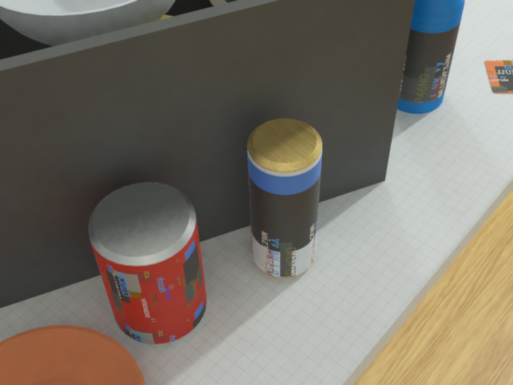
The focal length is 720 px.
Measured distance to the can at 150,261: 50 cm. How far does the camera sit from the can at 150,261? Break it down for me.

Distance ≈ 50.0 cm, as given
Answer: 50.0 cm
